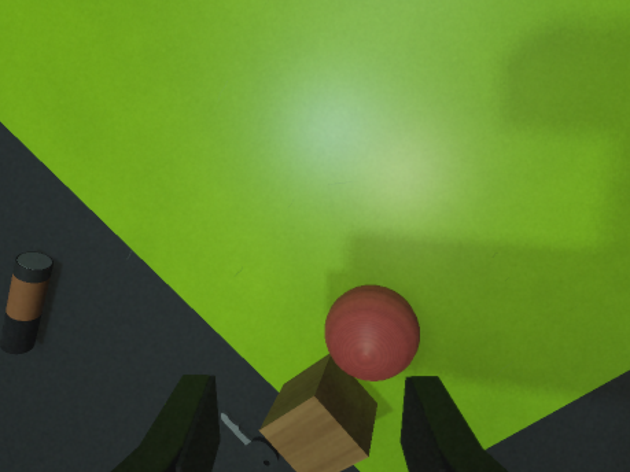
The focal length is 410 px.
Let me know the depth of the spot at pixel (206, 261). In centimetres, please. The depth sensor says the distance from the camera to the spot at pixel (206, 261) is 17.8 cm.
17.8 cm

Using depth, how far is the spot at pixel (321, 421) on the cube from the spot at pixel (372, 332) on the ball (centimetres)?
roughly 4.4 cm

